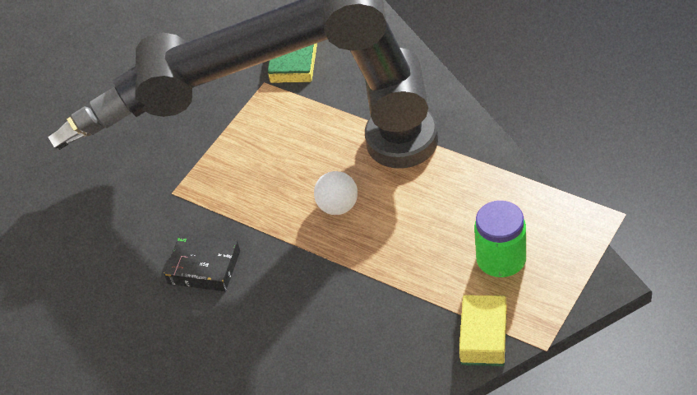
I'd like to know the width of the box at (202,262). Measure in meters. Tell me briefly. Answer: The width across the box at (202,262) works out to 0.1m.
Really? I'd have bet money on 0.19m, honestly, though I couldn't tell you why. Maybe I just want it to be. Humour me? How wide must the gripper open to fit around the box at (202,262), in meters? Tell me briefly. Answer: The box at (202,262) measures 0.1m across.
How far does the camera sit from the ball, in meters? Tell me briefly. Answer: In camera coordinates, the ball has a depth of 1.97m.
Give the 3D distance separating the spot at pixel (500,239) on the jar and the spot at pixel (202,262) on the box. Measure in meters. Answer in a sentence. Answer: A straight line from the spot at pixel (500,239) on the jar to the spot at pixel (202,262) on the box would be 0.45m long.
